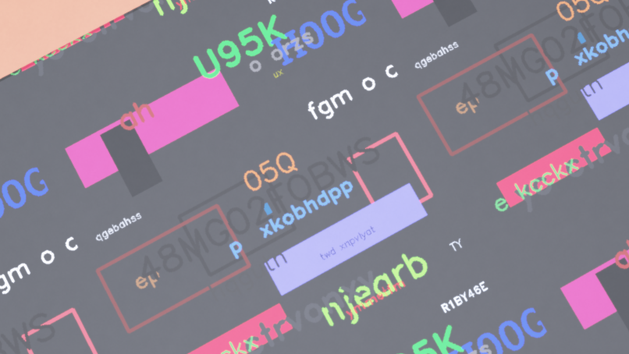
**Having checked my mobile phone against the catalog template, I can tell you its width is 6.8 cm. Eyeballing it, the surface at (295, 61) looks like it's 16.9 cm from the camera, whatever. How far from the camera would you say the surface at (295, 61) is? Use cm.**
approximately 20.4 cm

